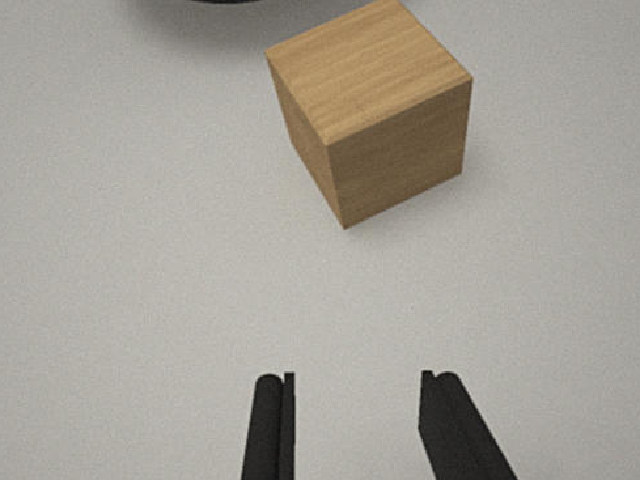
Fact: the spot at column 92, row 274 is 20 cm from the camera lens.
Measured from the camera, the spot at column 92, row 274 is 20 cm away.
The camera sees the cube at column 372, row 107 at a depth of 15.5 cm.
